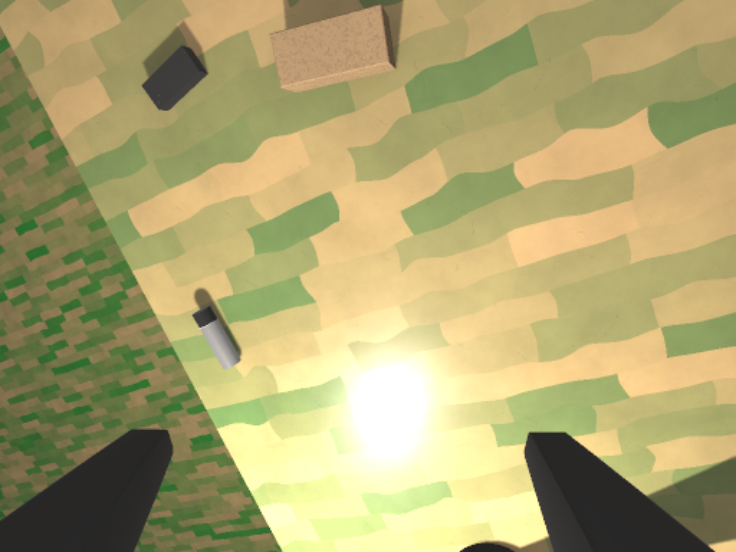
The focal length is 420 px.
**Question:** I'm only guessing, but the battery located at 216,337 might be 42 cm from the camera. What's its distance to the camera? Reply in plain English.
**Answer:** The depth of the battery located at 216,337 is 45.2 cm.

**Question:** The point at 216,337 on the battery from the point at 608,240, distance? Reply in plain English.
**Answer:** A straight line from the point at 216,337 on the battery to the point at 608,240 would be 39.3 cm long.

